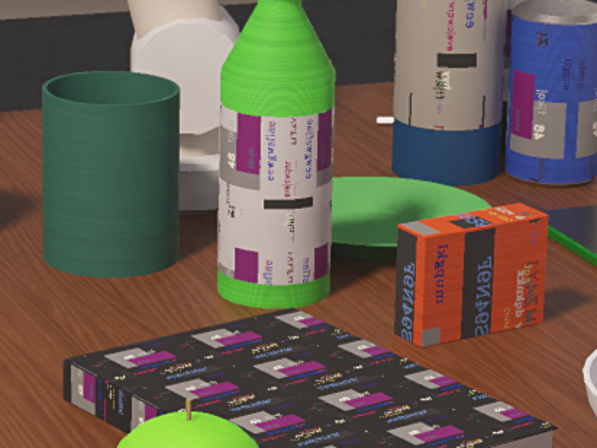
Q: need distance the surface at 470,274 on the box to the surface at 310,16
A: ~4.83 m
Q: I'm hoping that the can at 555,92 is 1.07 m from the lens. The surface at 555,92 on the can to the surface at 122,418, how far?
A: ~0.55 m
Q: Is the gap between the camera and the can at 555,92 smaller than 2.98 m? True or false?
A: true
